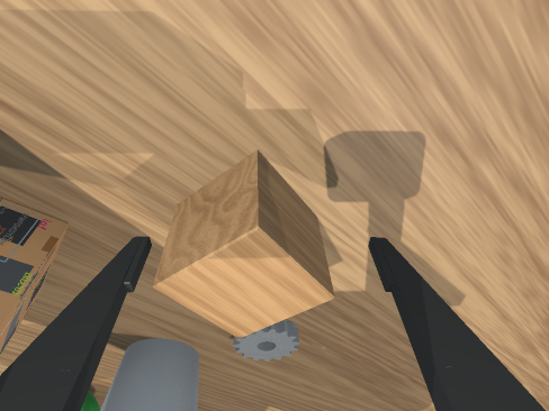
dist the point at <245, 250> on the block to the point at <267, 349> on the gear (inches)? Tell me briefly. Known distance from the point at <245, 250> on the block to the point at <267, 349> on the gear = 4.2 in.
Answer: Straight line: 4.2 in.
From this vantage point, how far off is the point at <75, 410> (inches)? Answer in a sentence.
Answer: It's 2.2 in away.
